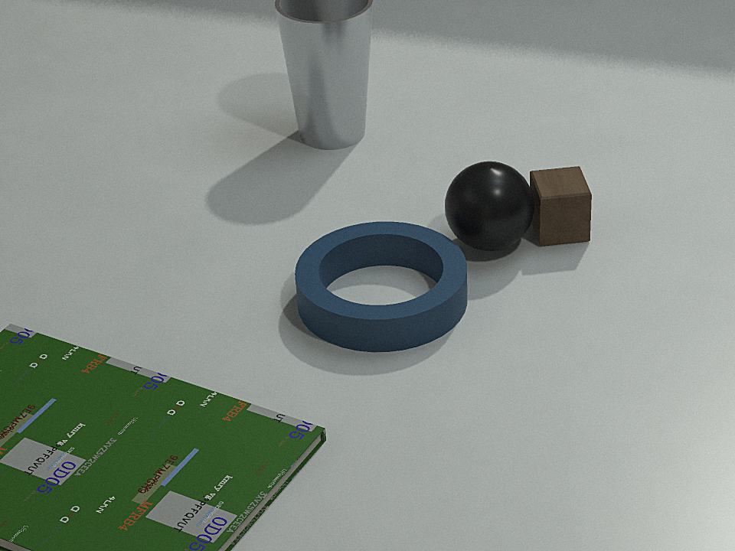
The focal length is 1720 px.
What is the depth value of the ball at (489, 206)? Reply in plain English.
I'd estimate 106.2 cm.

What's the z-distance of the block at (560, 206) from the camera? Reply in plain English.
About 108.4 cm from the camera.

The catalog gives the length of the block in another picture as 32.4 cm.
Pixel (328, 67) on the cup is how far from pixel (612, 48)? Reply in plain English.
roughly 26.4 cm

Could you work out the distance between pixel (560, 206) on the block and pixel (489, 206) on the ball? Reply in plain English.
Somewhere around 5.1 cm.

